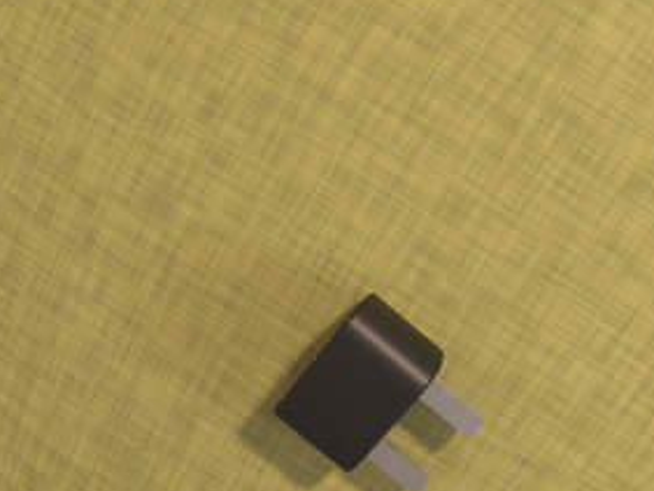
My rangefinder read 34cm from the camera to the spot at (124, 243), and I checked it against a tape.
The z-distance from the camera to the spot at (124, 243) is 34cm.
